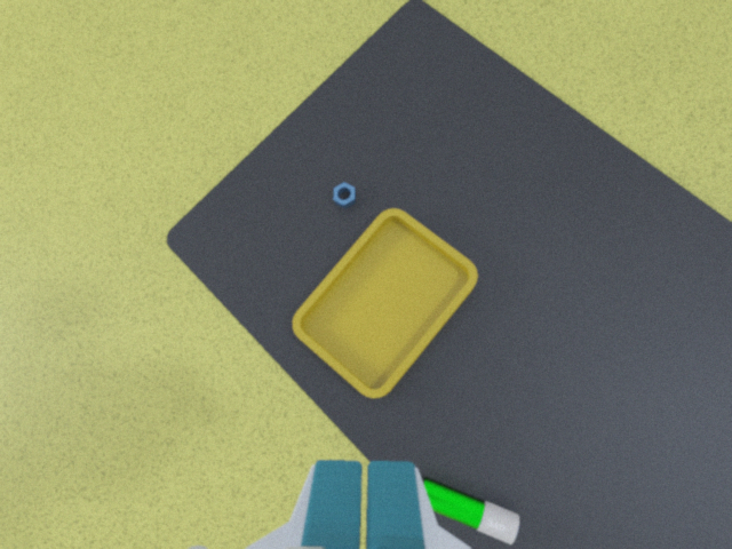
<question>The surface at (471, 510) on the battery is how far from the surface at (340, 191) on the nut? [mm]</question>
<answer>192</answer>
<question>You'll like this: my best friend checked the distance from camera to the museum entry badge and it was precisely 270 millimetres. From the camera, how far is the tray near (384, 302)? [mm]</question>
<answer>279</answer>
